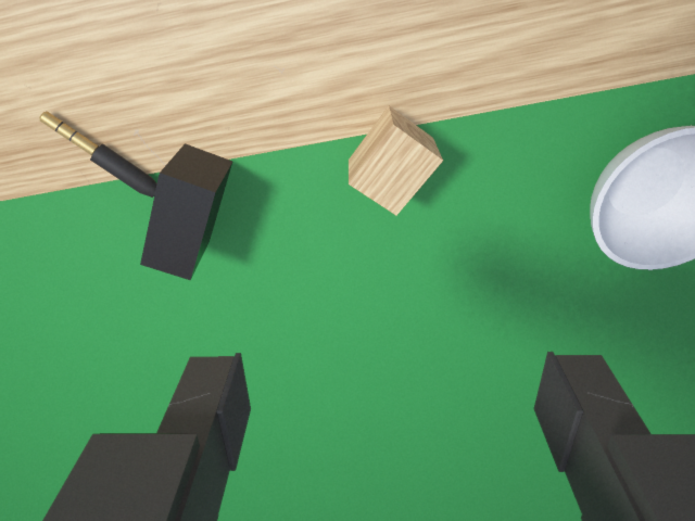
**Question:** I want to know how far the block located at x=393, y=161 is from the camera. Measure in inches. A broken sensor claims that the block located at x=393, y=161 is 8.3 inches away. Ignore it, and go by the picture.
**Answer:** 9.2 inches

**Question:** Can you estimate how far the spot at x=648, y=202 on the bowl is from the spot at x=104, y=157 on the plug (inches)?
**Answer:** 11.9 inches

